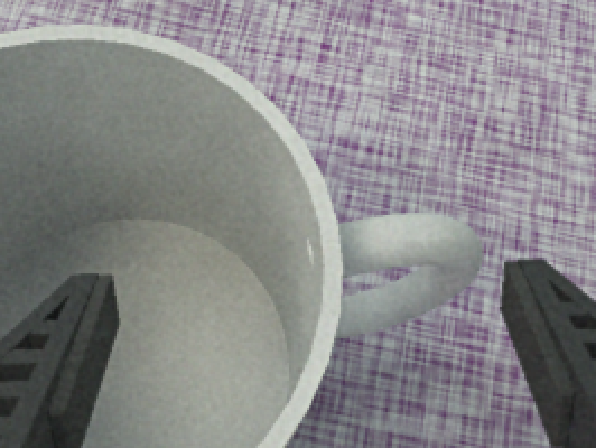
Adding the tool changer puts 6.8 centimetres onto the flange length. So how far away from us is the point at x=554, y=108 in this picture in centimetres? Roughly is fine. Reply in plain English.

Somewhere near 26 centimetres.

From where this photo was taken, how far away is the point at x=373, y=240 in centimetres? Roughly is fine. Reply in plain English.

15 centimetres from the camera.

